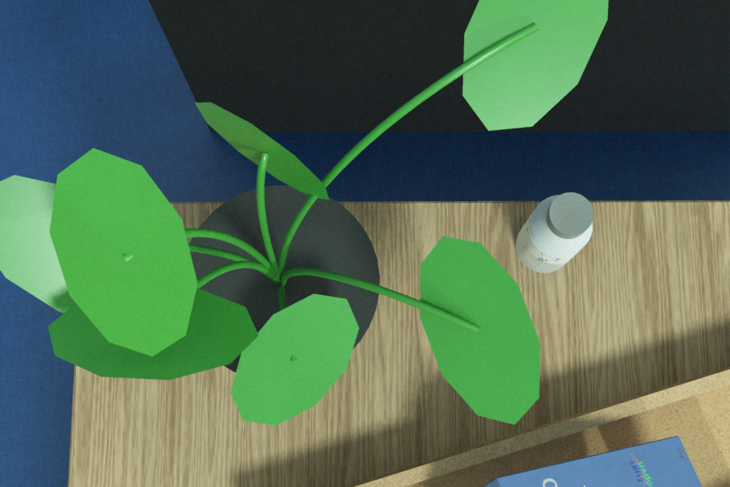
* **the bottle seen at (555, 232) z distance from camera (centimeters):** 69.4
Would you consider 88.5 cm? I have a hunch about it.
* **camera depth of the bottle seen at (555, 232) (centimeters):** 69.4
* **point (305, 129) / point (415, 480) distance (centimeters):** 92.5
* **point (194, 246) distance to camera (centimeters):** 53.3
